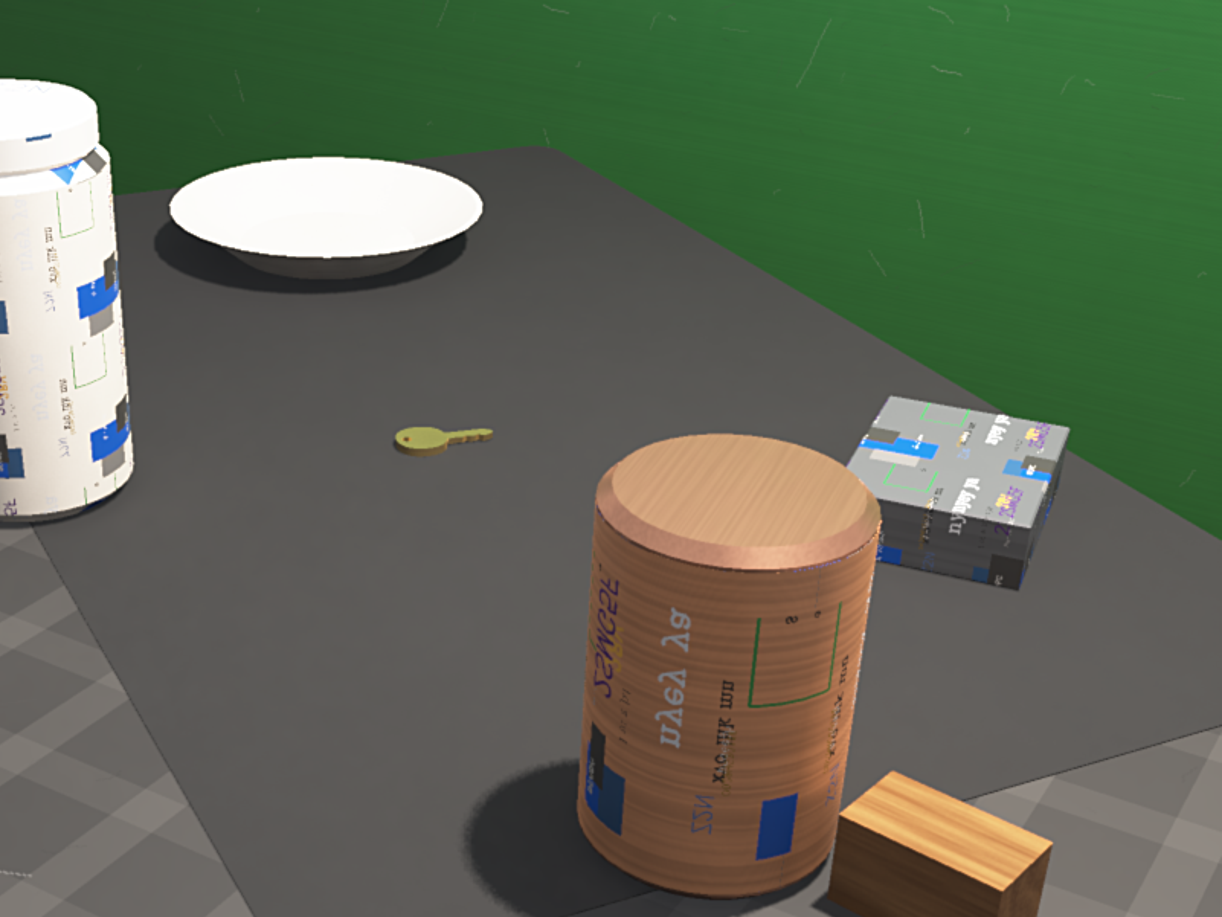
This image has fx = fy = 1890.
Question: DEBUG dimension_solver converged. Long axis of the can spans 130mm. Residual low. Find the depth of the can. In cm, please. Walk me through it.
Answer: Physical span = 13.0 cm (given)
Opposite edges: (707, 899), (743, 435)
Span in the image = √((743 - 707)² + (899 - 435)²) = 465 px
Depth = focal length · physical span / span in the image = 1890 · 13.0 / 465 = 52.8 cm
